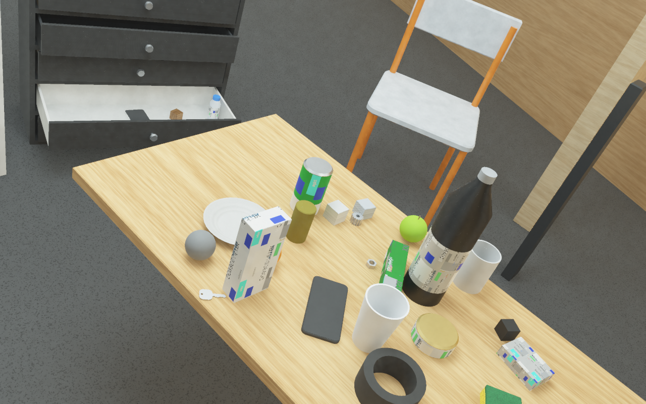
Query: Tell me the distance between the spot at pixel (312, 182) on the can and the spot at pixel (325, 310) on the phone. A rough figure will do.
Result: That's roughly 28cm.
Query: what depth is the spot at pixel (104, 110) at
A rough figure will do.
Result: It's 223cm away.
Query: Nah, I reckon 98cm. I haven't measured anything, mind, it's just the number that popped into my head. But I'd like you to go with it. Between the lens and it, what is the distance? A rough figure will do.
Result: Roughly 223cm.
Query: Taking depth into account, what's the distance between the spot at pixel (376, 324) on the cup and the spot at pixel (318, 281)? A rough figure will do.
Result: 19cm
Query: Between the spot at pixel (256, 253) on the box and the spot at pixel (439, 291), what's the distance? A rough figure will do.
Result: The distance is about 40cm.
